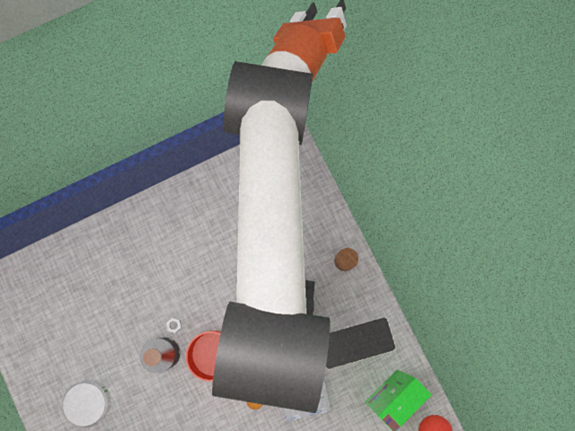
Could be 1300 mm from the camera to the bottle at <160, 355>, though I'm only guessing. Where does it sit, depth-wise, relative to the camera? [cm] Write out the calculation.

True size ≈ 5.7 cm
Opposite edges: (155, 339), (165, 370)
Apparent size = √((165 - 155)² + (370 - 339)²) = 33 px
Focal length ≈ 670 px
Distance = focal length × true size / apparent size = 670 × 5.7 / 33 = 115.7 cm
